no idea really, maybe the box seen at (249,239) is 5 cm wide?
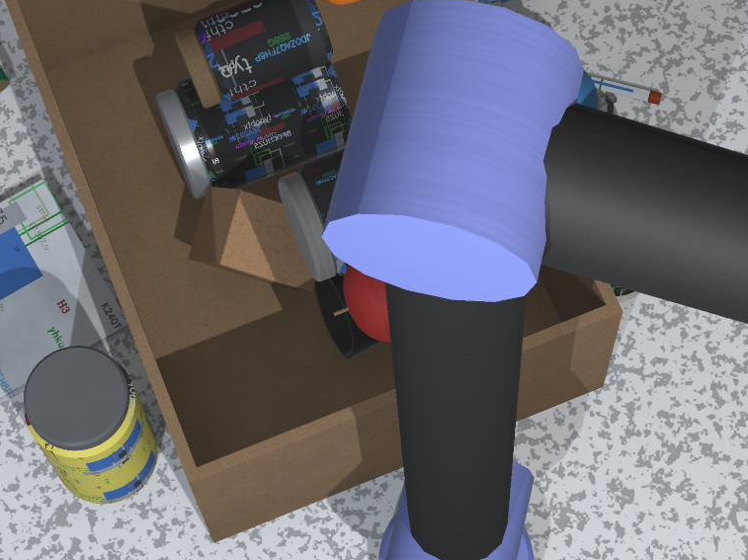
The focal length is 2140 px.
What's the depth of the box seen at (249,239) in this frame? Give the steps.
Physical size ≈ 7.8 cm
Edges: (198, 219), (299, 249)
Size in the image = √((299 − 198)² + (249 − 219)²) = 105 px
Depth = focal length × physical size / size in the image = 2140 × 7.8 / 105 = 159.0 cm
